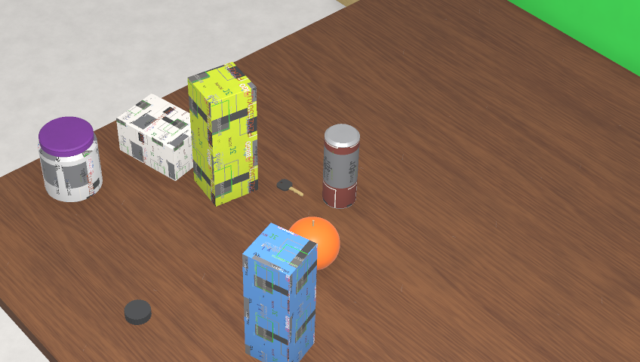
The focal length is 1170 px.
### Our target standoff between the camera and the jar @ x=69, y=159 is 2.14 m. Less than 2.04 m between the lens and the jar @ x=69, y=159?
Yes

